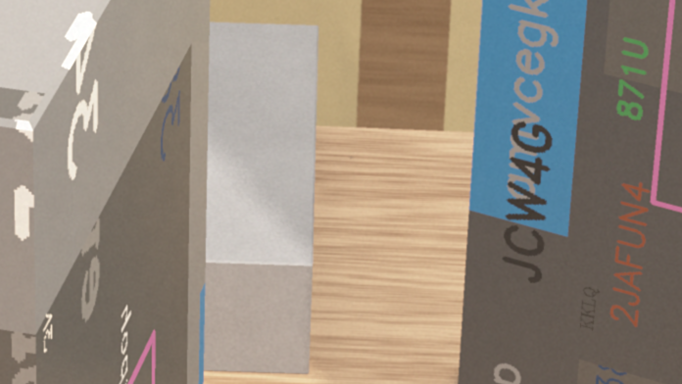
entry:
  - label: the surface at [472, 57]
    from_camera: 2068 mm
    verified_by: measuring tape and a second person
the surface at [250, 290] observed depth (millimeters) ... 570
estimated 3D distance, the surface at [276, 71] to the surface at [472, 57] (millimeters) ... 1449
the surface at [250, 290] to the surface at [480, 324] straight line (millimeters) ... 59
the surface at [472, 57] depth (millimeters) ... 2068
